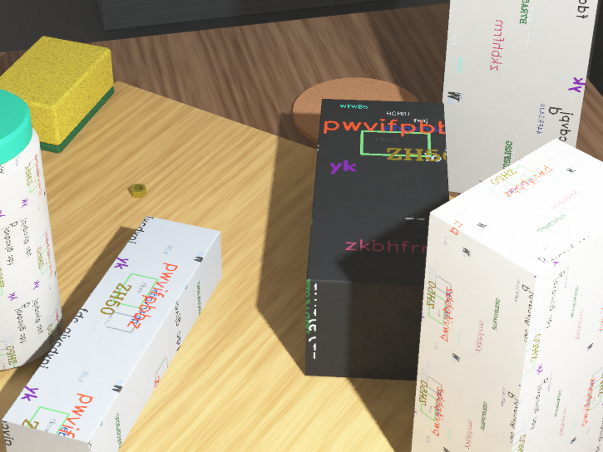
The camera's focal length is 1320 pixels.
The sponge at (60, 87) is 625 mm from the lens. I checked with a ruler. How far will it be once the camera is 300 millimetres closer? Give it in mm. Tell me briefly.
That comes to 325 millimetres.
